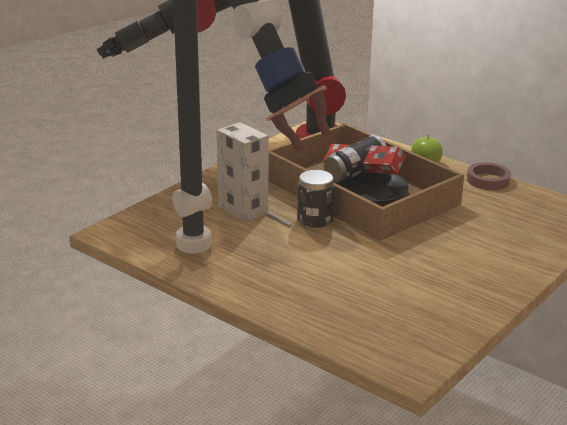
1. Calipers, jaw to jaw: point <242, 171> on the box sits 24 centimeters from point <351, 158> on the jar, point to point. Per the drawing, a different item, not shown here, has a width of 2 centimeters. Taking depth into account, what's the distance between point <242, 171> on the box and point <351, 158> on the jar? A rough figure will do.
24 centimeters.
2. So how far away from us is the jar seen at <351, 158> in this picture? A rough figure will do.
191 centimeters.
